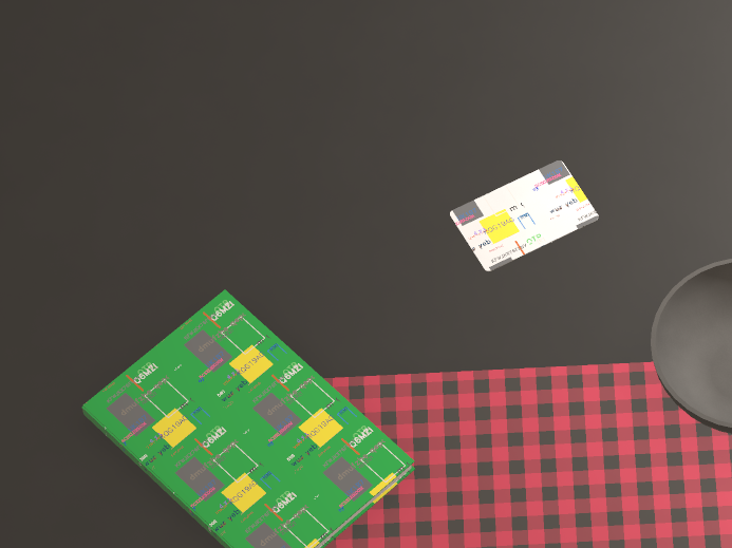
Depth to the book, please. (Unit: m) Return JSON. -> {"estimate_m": 2.2}
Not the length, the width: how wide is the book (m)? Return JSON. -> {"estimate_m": 0.13}
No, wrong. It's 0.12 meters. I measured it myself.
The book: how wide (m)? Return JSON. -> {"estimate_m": 0.12}
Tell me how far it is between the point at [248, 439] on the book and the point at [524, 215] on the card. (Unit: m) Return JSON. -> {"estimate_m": 0.24}
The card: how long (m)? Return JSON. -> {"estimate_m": 0.08}
